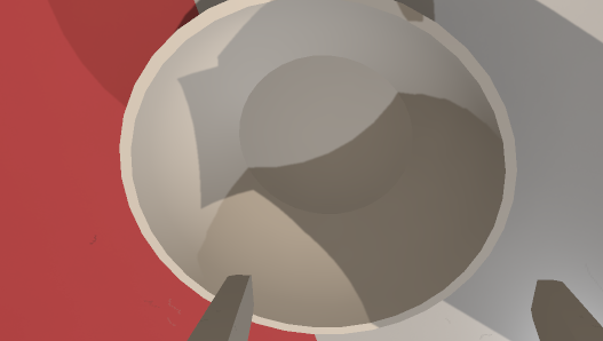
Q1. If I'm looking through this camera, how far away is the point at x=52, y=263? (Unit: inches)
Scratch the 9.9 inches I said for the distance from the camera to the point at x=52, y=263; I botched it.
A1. 8.8 inches.

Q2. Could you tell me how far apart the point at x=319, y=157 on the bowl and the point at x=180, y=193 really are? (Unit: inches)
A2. 1.8 inches.

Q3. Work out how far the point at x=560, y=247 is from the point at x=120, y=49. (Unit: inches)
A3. 6.5 inches.

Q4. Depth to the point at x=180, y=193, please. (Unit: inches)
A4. 6.9 inches.

